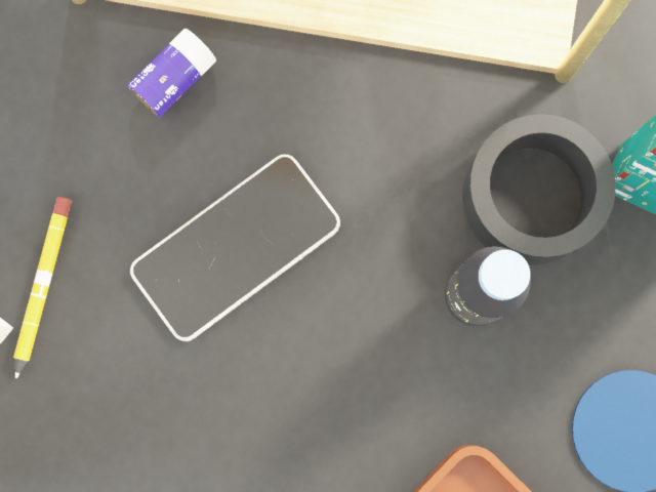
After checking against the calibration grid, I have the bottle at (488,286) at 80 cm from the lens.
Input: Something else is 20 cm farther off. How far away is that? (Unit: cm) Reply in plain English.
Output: It works out to 100 cm.
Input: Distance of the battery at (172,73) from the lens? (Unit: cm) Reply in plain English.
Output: Depth: 96 cm.
